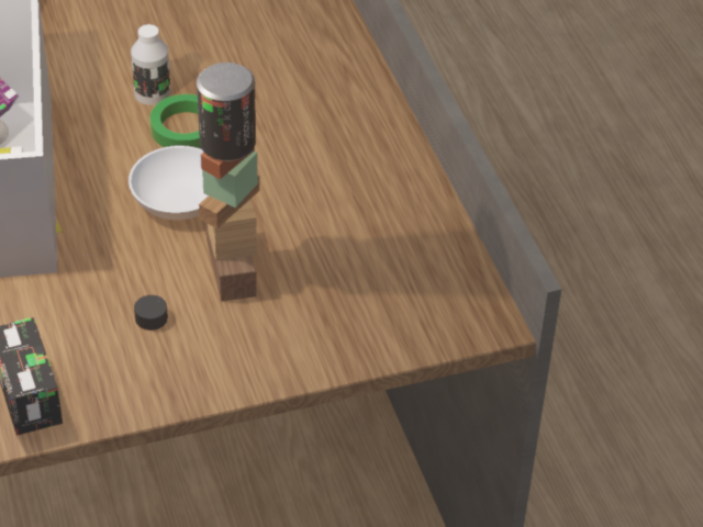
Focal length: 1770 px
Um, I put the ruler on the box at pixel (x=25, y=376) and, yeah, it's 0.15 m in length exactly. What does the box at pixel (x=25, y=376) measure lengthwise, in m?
0.15
